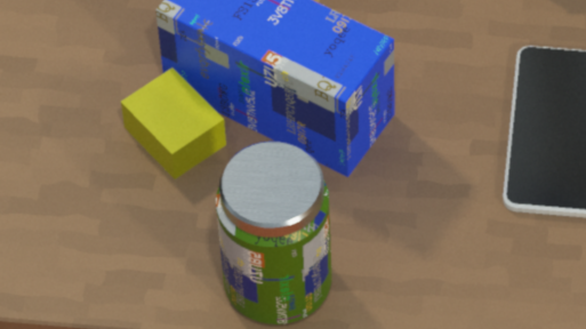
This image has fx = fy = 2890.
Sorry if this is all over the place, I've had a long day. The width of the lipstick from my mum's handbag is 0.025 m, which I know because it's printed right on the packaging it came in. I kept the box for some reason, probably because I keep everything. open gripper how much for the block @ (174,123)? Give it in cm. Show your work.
Distance from the camera ≈ 203.5 cm
Opposite edges: (140, 89), (206, 157)
Apparent span = √((206 - 140)² + (157 - 89)²) = 95 px
Actual span = distance from the camera · apparent span / focal length = 203.5 · 95 / 2890 = 6.7 cm
